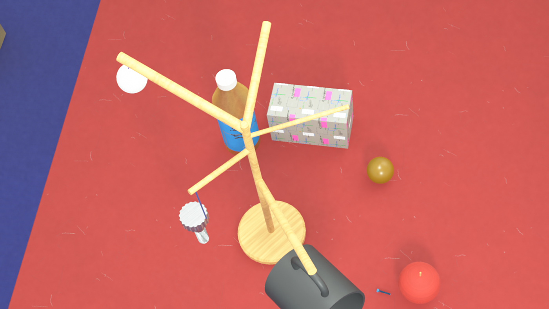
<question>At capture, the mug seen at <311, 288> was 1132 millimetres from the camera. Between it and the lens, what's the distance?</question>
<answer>The camera is 1132 millimetres from the mug seen at <311, 288>.</answer>
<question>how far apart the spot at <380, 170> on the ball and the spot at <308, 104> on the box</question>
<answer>Straight line: 169 millimetres.</answer>
